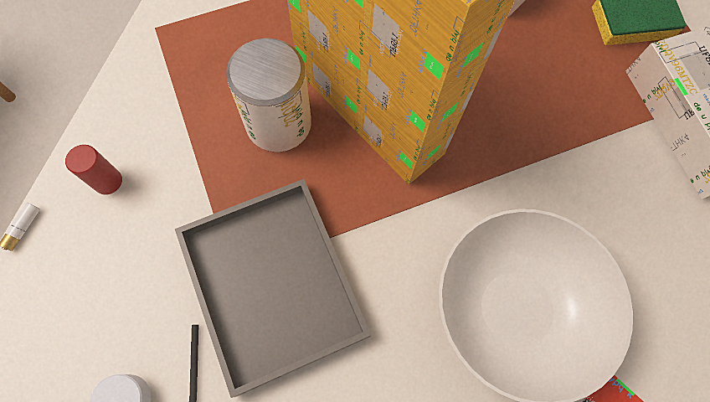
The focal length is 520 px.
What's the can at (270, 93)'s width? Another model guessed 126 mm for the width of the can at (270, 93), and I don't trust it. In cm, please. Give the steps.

Depth ≈ 48.7 cm
Edges: (237, 106), (306, 83)
Size in pixels = √((306 - 237)² + (106 - 83)²) = 73 px
Physical size = depth × size in pixels / focal length = 48.7 × 73 / 520 = 6.8 cm
